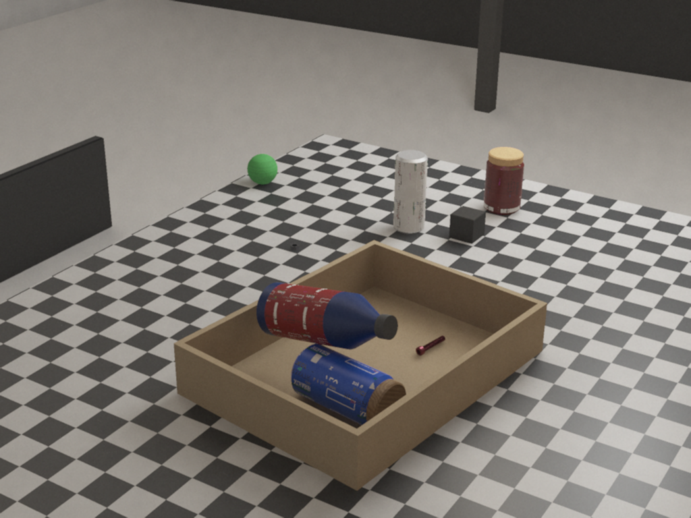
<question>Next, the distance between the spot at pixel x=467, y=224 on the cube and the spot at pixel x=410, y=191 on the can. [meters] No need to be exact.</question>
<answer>approx. 0.1 m</answer>
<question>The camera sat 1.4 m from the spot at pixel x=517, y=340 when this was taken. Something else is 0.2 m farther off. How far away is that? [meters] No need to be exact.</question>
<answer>1.6 m</answer>
